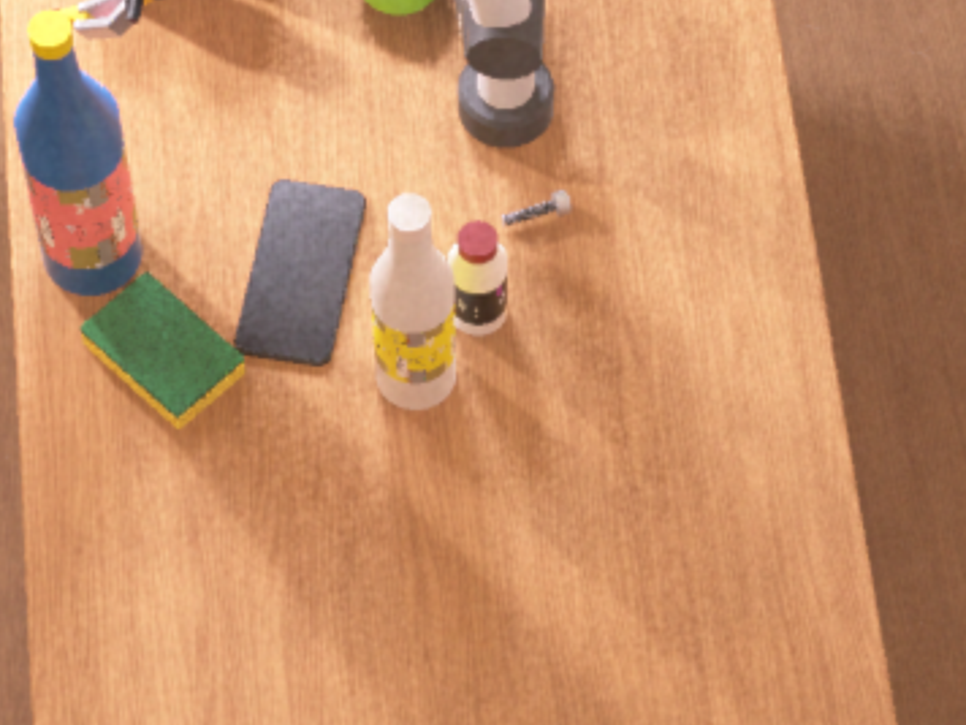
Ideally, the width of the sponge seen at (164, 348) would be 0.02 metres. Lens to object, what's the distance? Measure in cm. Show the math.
True size ≈ 7.3 cm
Edge pixels: (131, 383), (195, 313)
Apparent size = √((195 − 131)² + (383 − 313)²) = 95 px
Focal length ≈ 3640 px
Distance = focal length × true size / apparent size = 3640 × 7.3 / 95 = 279.7 cm
